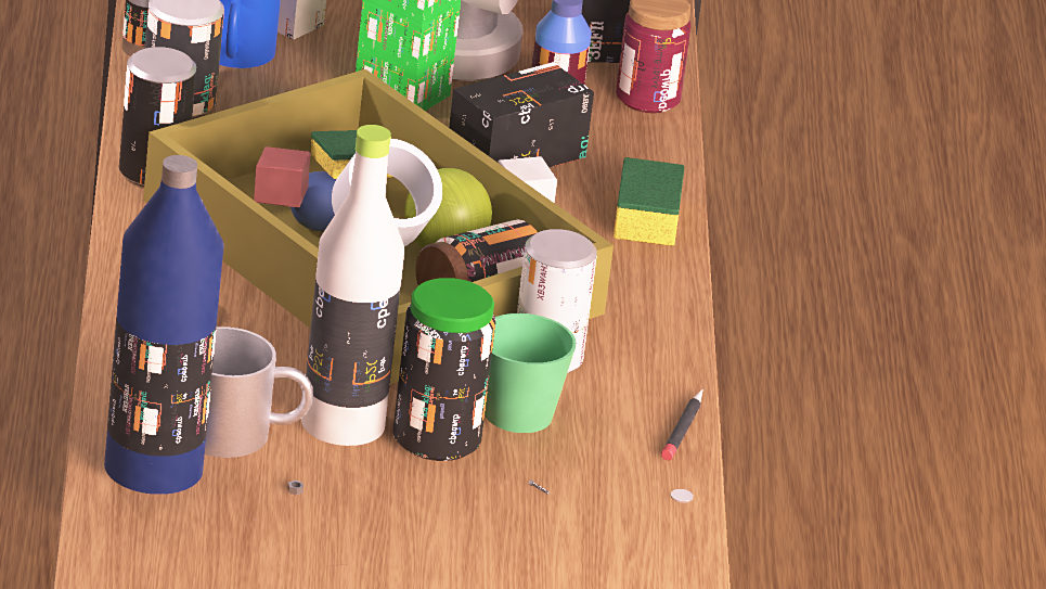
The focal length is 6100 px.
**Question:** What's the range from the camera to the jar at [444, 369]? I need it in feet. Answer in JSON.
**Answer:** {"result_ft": 17.7}

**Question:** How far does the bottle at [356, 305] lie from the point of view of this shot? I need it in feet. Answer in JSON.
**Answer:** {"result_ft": 17.7}

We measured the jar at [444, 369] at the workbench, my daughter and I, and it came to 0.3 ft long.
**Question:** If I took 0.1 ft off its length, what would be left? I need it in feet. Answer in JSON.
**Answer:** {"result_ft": 0.2}

